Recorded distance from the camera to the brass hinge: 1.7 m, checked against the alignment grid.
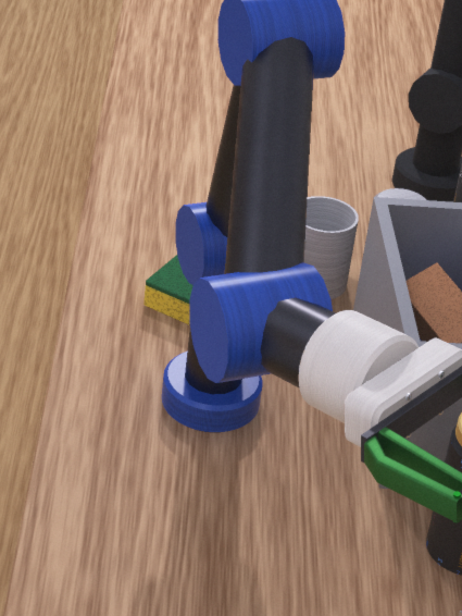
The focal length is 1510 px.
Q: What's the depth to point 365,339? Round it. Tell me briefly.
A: Its depth is about 1.01 m.
